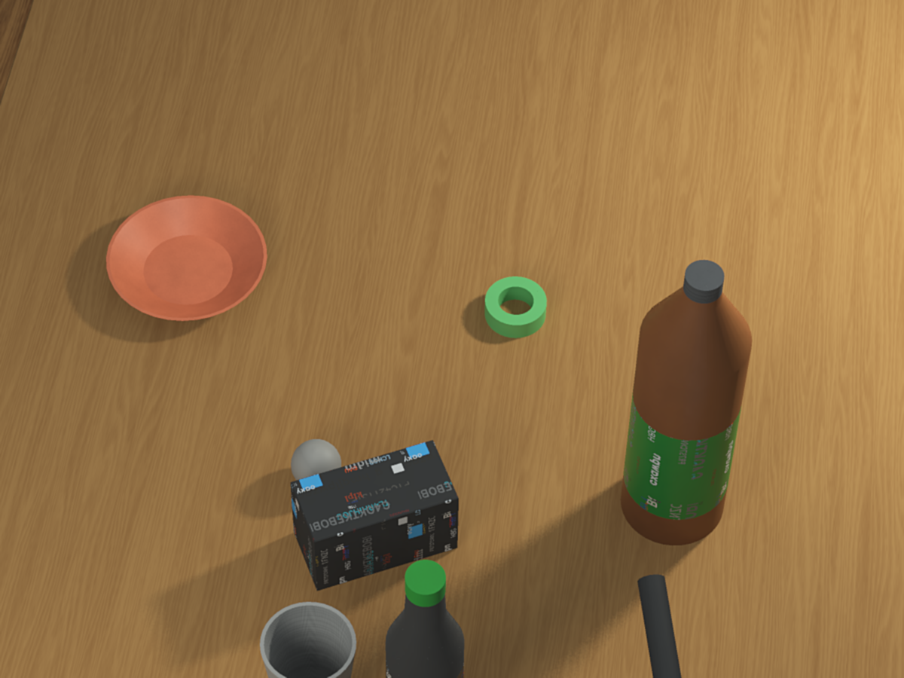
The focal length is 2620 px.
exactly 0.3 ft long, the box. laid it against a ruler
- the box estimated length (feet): 0.3
